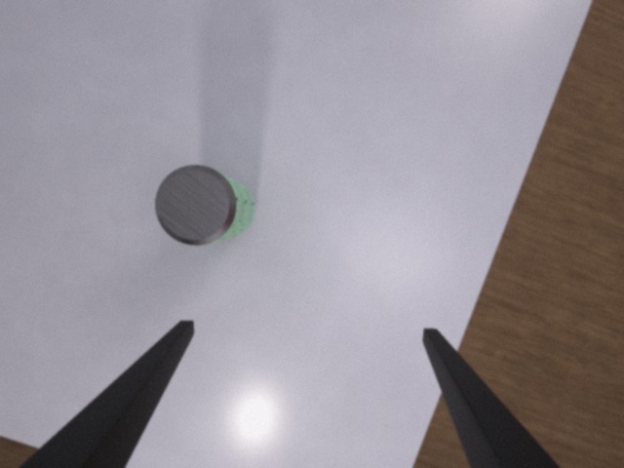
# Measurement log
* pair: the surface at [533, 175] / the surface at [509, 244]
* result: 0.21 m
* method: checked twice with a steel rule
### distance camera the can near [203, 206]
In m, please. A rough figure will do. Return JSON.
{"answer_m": 0.26}

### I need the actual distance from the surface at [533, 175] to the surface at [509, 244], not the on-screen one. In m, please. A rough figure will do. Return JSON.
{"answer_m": 0.21}

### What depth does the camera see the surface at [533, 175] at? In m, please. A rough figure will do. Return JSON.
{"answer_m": 1.17}

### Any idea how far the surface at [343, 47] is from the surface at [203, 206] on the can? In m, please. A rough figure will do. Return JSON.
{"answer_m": 0.24}

